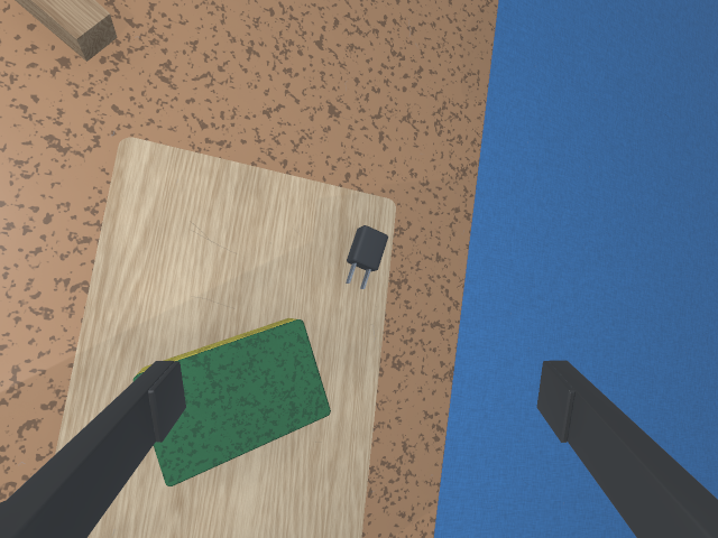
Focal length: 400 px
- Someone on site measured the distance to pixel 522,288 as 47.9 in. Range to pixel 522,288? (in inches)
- The scene depth at pixel 522,288 is 47.9 in.
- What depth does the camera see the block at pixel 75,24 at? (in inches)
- The range from the camera to the block at pixel 75,24 is 9.5 in.
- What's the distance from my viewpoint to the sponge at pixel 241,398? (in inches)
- Along the camera's viewing axis, the sponge at pixel 241,398 is 9.7 in out.
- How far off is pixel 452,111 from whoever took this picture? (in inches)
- The scene depth at pixel 452,111 is 14.5 in.
